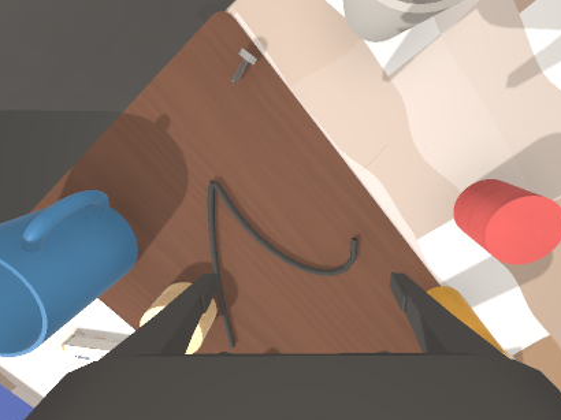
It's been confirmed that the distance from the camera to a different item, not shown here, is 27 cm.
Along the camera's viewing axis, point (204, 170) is 22.5 cm out.
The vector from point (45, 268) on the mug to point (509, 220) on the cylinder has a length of 30.2 cm.
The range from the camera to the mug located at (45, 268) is 18.5 cm.
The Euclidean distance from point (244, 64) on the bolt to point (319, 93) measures 5.7 cm.
